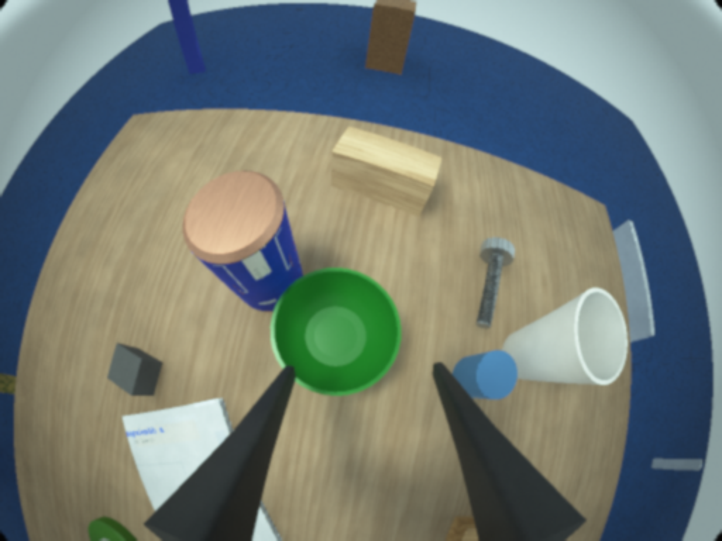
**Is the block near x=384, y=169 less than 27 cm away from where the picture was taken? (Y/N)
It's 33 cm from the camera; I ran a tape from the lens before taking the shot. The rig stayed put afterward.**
N

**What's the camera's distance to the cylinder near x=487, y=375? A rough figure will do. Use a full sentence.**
The camera sees the cylinder near x=487, y=375 at a depth of 25 cm.

